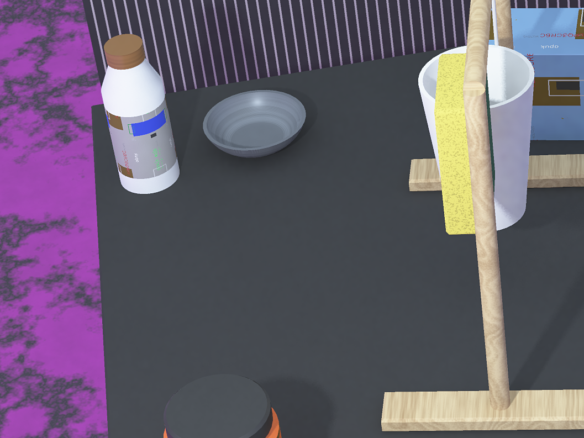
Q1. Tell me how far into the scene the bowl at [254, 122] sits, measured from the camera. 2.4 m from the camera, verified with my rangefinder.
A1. 2.4 m

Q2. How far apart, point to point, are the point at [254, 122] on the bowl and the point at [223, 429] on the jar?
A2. about 0.65 m

